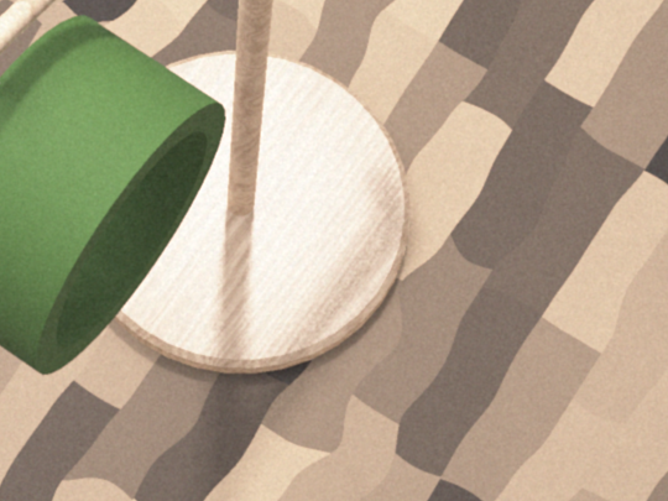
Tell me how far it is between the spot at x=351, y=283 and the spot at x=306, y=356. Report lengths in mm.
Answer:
39 mm
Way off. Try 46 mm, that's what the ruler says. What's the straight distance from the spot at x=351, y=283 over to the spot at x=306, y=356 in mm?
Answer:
46 mm
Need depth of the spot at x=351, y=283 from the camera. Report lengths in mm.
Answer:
1246 mm
